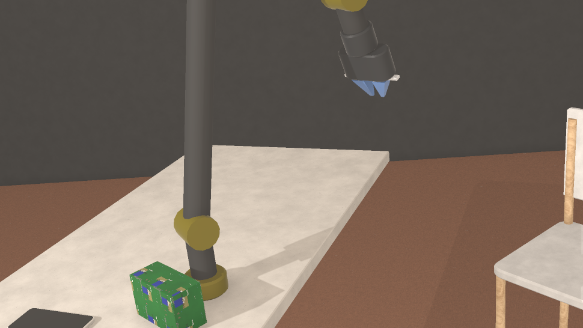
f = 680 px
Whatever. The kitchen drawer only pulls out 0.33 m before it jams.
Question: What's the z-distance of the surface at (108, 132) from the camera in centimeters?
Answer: 430.2 cm.

